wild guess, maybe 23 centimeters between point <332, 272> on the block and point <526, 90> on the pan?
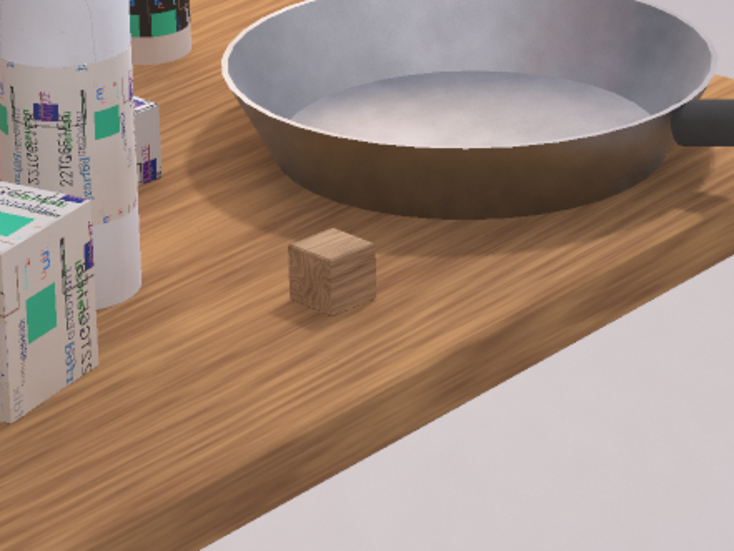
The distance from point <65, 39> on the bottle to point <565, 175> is 26 centimeters.
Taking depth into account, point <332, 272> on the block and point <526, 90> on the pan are 28 centimeters apart.
